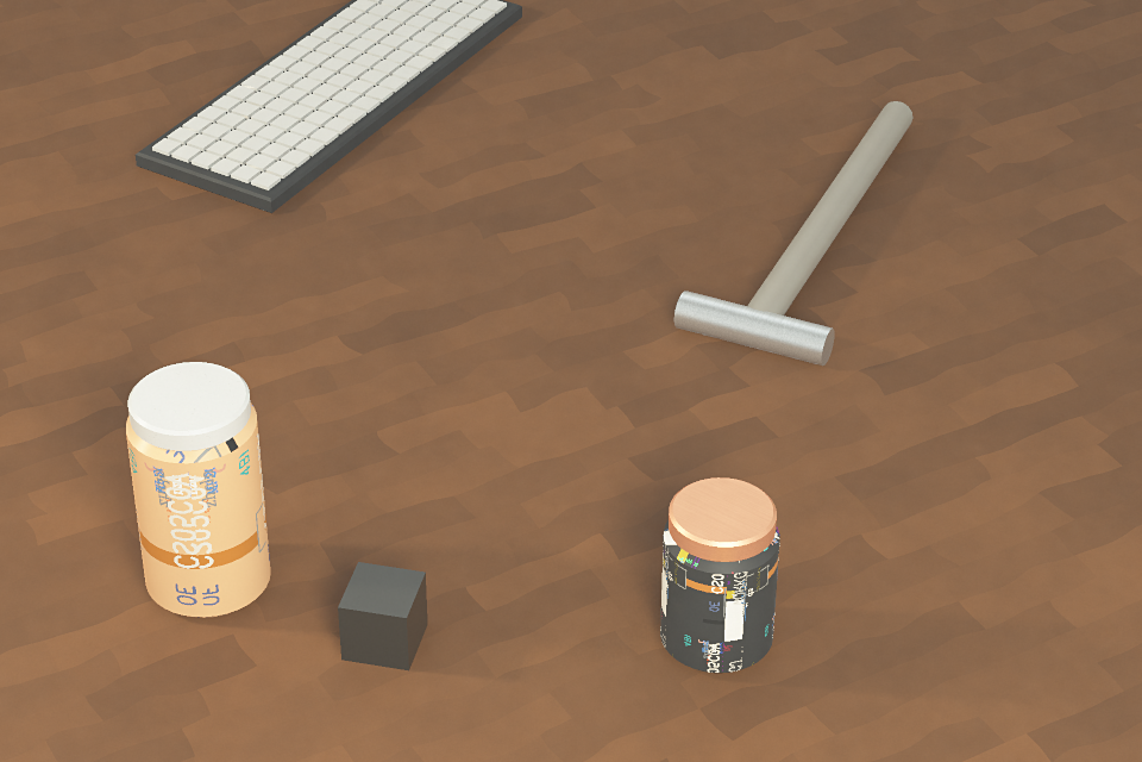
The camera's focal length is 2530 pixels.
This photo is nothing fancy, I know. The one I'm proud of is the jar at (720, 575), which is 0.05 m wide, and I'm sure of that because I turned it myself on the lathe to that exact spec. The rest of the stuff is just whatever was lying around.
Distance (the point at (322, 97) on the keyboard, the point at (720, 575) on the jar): 0.54 m.
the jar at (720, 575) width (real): 0.05 m.
